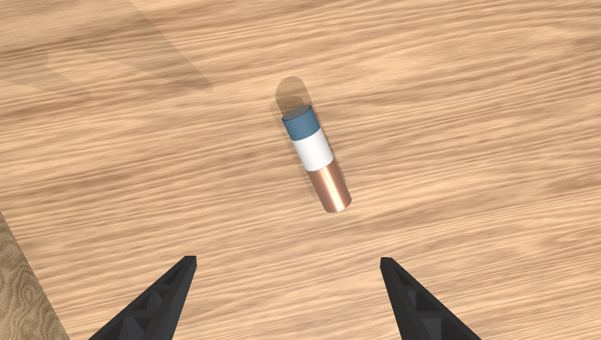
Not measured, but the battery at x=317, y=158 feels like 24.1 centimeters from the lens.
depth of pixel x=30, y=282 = 25.3 centimeters.
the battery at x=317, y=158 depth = 21.5 centimeters.
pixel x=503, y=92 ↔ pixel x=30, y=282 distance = 32.9 centimeters.
